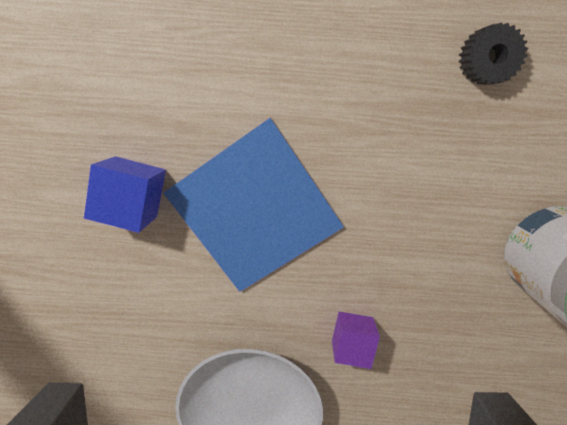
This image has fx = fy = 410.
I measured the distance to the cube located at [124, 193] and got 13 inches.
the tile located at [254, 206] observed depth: 14.6 inches.
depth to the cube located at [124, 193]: 13 inches.
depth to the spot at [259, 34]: 13.3 inches.
